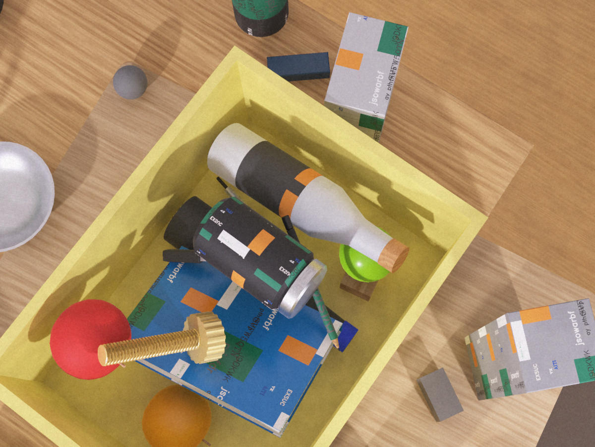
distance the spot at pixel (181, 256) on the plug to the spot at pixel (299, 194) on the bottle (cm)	14.1
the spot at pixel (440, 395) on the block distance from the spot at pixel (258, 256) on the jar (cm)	26.5
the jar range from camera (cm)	79.1
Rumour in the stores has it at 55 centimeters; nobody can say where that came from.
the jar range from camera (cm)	79.1
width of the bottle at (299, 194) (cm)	5.9
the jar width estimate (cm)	6.6
